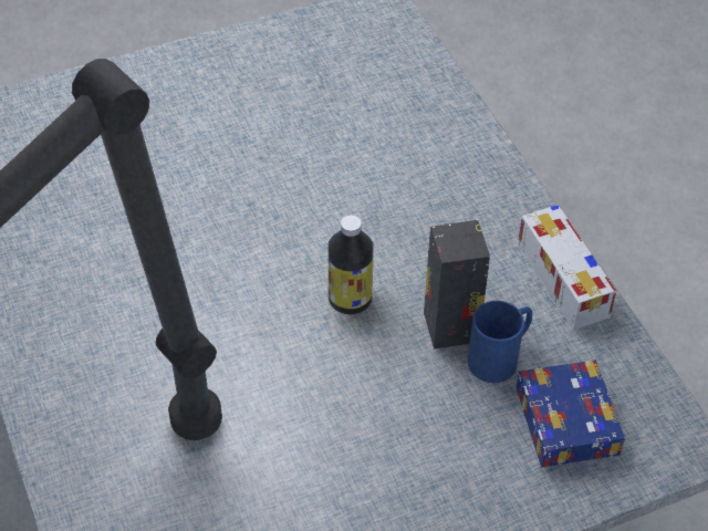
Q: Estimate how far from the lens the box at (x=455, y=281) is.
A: 197 centimeters
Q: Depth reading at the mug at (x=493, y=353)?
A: 200 centimeters
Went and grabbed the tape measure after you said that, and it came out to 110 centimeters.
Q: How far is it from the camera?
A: 110 centimeters
